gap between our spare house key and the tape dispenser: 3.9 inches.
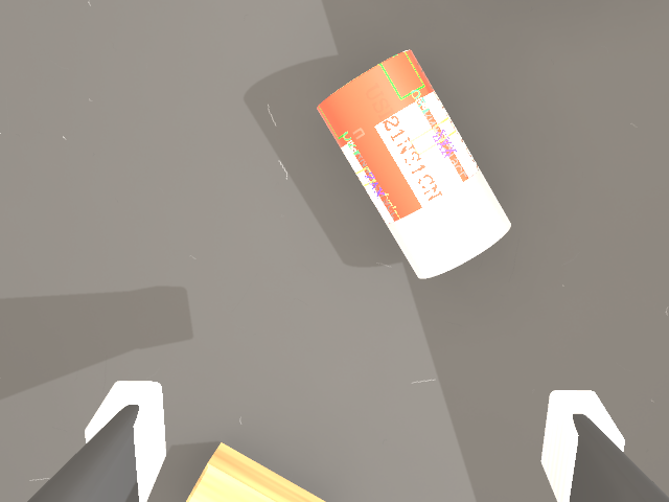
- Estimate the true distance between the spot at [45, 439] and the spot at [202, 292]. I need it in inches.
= 3.4
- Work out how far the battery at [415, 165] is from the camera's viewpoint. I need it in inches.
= 7.9
